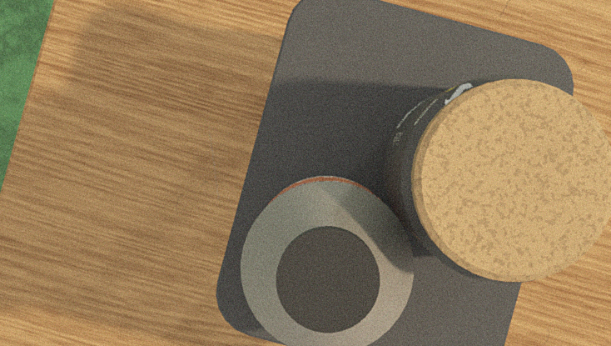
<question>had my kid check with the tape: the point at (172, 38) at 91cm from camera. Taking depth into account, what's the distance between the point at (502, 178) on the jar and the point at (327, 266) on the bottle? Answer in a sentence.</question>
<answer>I get 7cm.</answer>
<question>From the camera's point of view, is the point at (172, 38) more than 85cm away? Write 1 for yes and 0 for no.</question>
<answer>1</answer>
